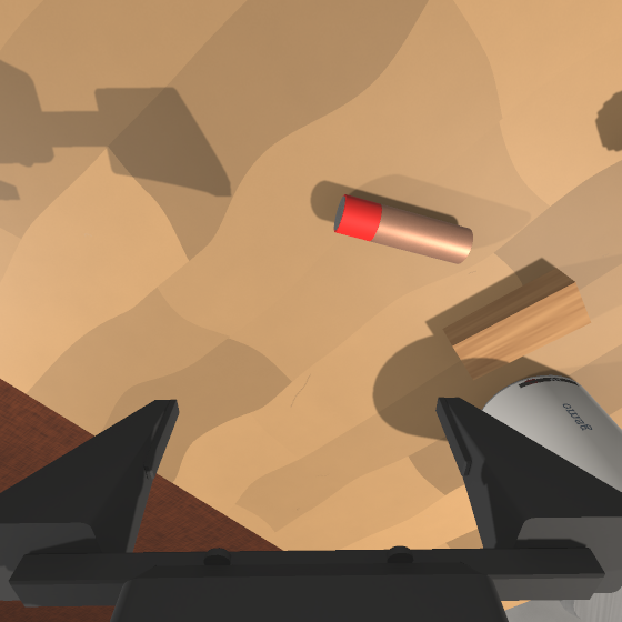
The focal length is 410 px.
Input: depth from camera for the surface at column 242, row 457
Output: It's about 0.29 meters away.
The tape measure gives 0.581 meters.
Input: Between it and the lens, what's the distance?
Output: It's 0.581 meters away.
